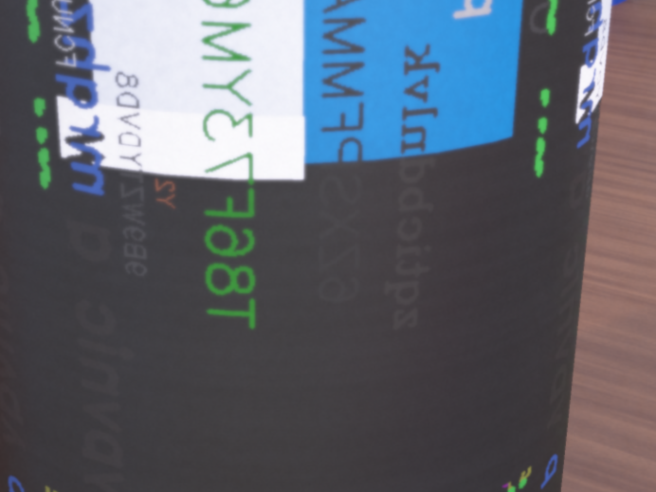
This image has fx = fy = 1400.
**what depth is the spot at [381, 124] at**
The camera sees the spot at [381, 124] at a depth of 12.4 centimeters.

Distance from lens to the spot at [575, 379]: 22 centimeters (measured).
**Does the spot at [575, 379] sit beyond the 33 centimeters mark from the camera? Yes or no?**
No.

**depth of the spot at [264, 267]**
The spot at [264, 267] sits 11.7 centimeters from the camera.

